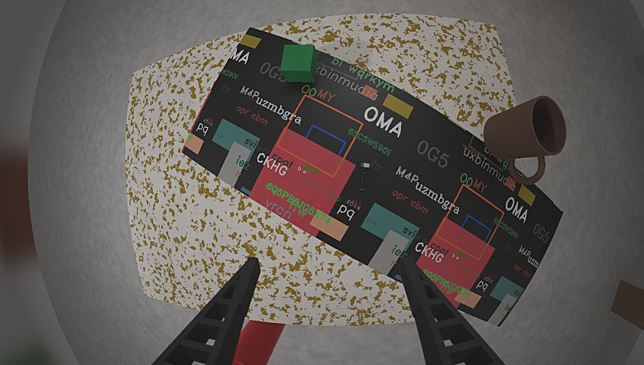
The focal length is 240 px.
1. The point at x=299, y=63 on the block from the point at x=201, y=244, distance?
around 326 mm
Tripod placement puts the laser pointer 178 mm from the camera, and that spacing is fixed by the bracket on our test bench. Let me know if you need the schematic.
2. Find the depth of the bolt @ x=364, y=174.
around 315 mm
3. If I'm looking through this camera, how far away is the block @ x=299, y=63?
around 287 mm
